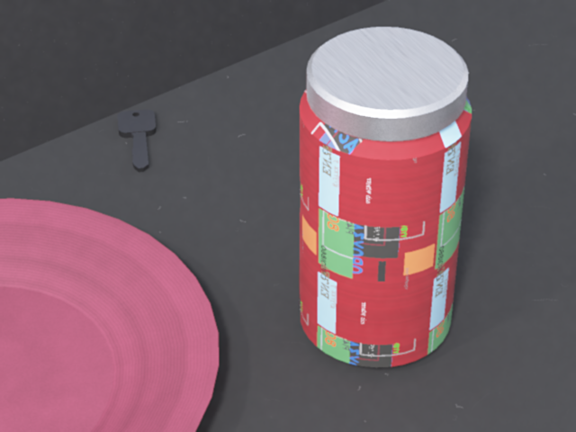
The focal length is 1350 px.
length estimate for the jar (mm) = 149
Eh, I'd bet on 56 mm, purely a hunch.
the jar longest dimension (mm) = 149
